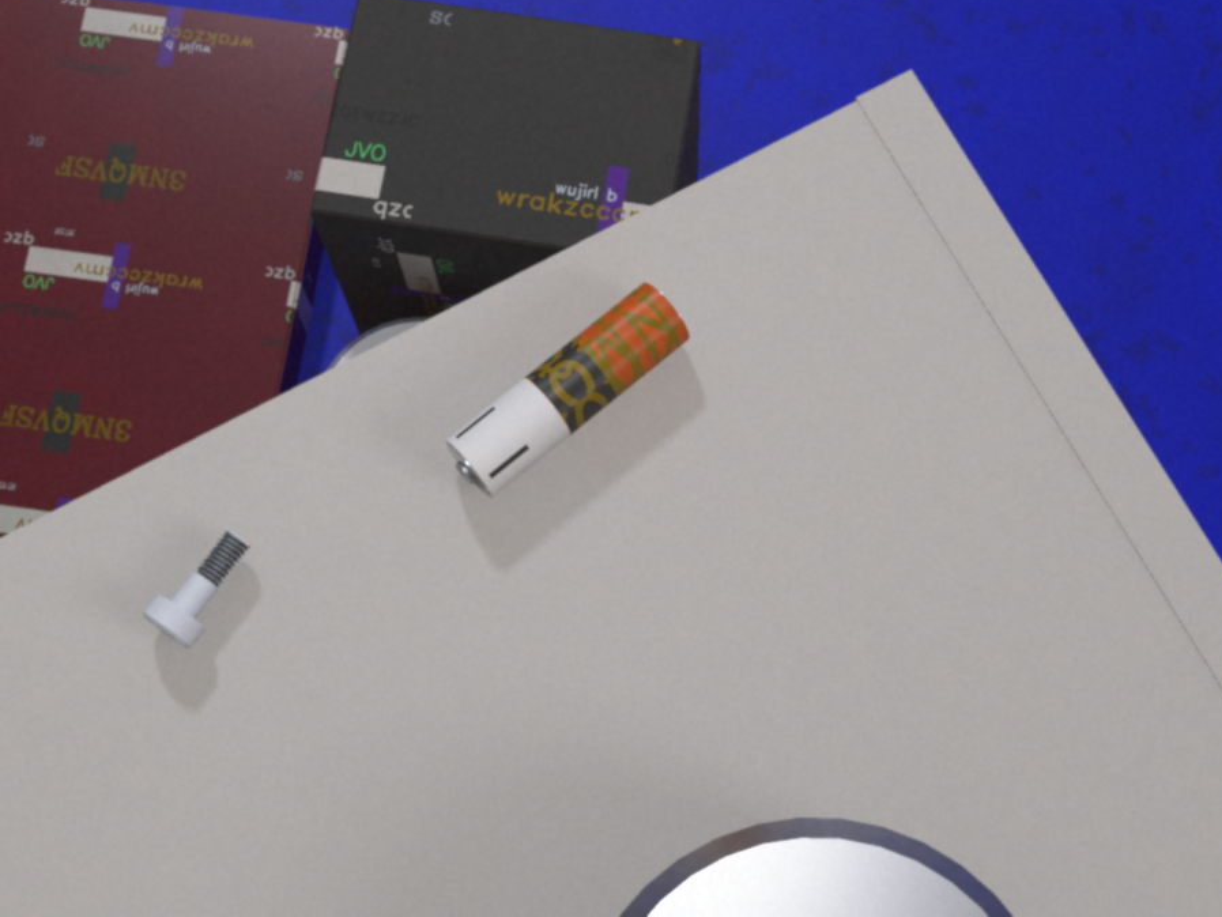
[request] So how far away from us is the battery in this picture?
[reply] 17.9 inches
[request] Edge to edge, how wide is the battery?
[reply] 0.5 inches
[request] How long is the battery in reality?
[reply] 2 inches
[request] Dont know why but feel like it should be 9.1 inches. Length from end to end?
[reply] 2 inches
